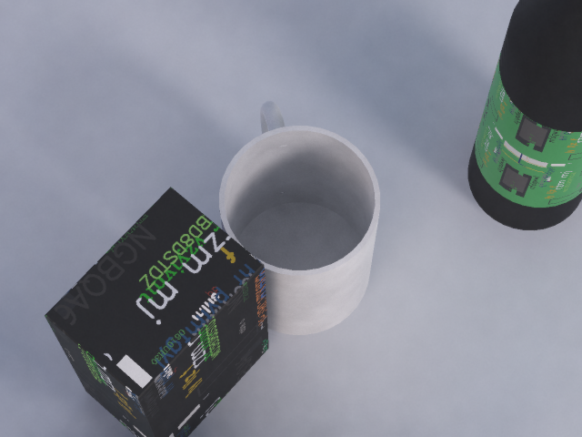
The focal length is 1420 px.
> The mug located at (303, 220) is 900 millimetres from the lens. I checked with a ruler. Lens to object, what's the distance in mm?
900 millimetres
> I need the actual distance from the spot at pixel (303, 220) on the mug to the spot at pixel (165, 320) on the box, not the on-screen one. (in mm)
about 203 millimetres
